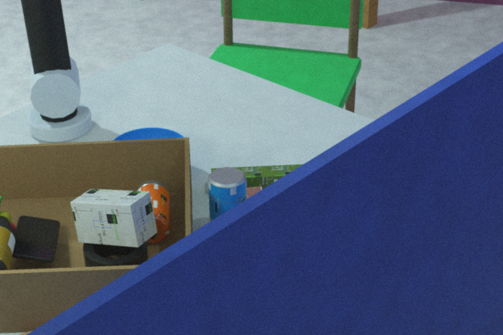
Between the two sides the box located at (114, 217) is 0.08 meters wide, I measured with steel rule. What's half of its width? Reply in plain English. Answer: It works out to 0.04 meters.
